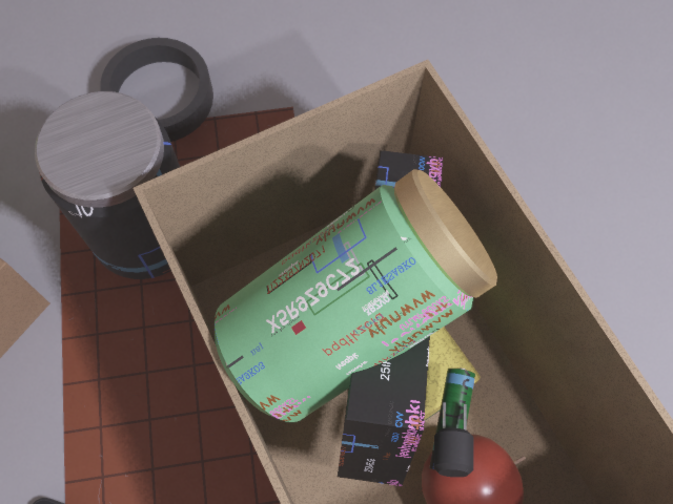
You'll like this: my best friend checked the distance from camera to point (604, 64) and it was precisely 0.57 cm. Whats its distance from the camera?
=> That 0.57 cm doesn't fit this picture. I'd estimate 69 cm.
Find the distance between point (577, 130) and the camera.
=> roughly 66.3 cm
